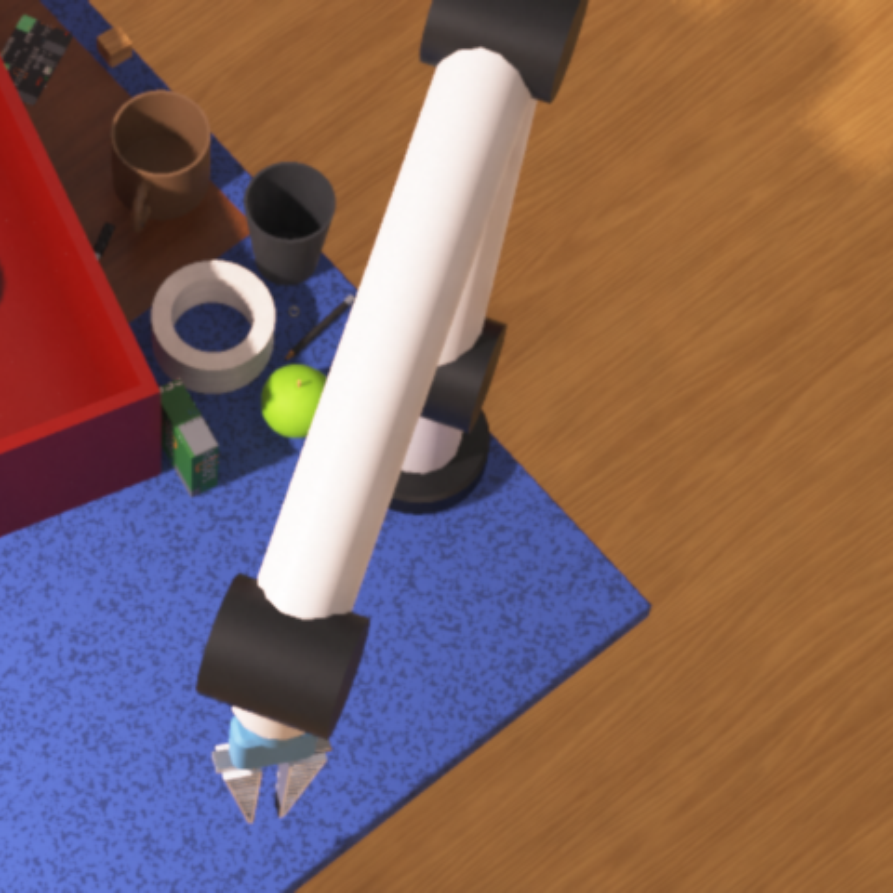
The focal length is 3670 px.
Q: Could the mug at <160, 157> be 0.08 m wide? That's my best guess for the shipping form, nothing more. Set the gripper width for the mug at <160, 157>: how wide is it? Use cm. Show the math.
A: Depth ~ 334.2 cm
Edges: (112, 161), (209, 161)
Apparent size = 209 - 112 = 97 px
Real size = depth * apparent size / focal length = 334.2 * 97 / 3670 = 8.8 cm
